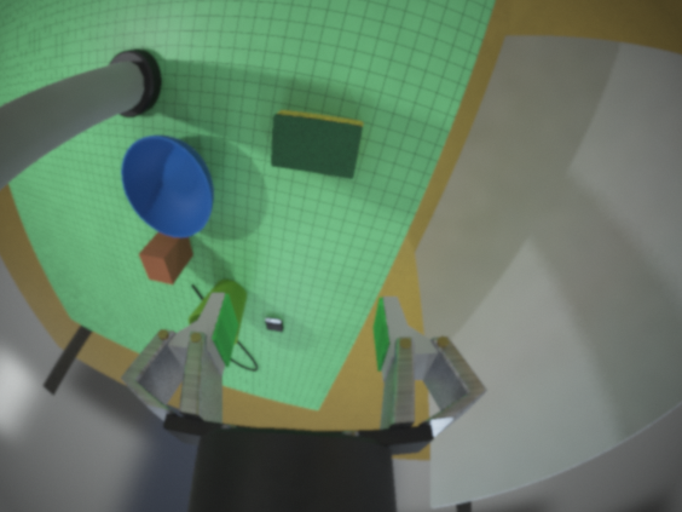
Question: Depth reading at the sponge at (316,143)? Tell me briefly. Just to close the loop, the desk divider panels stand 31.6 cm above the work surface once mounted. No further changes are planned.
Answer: The sponge at (316,143) sits 28.9 cm from the camera.

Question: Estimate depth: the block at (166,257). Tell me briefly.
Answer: The scene depth at the block at (166,257) is 36.3 cm.

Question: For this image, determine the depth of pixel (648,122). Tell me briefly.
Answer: Measured from the camera, pixel (648,122) is 27 cm away.

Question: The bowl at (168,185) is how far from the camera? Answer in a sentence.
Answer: The range from the camera to the bowl at (168,185) is 36 cm.

